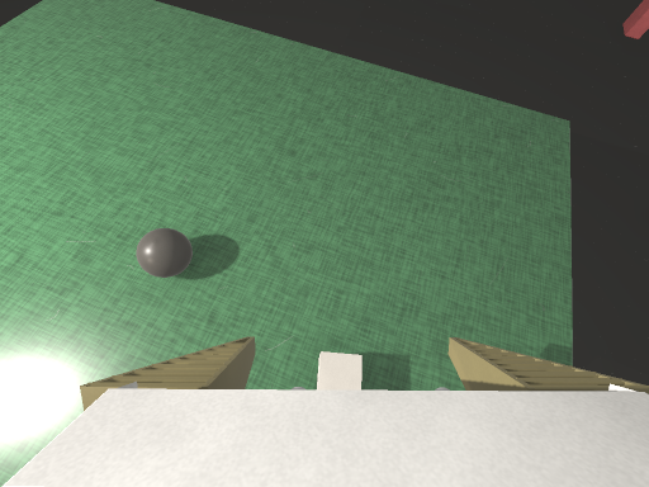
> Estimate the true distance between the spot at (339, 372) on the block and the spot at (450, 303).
12.8 centimetres
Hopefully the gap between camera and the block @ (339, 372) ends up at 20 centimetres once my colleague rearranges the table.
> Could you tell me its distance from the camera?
21.4 centimetres
